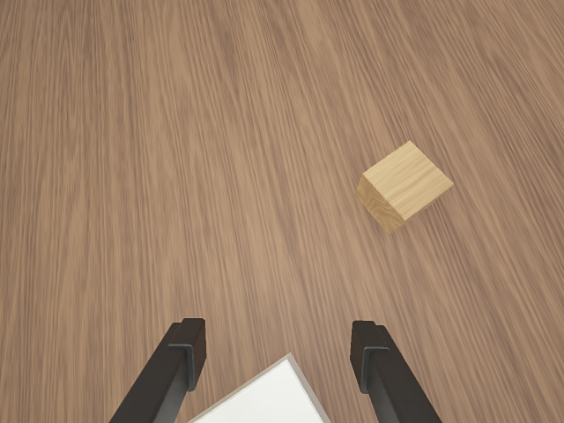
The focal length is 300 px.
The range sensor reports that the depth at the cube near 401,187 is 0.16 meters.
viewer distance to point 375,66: 0.226 meters
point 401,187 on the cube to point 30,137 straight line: 0.272 meters
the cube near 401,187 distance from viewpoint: 0.16 meters
